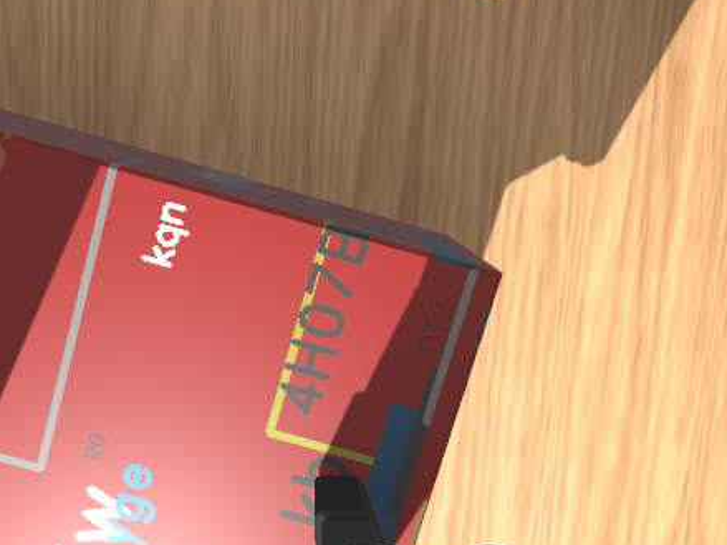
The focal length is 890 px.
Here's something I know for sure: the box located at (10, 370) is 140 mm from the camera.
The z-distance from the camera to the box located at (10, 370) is 140 mm.
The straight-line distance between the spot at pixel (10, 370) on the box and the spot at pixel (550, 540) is 136 mm.
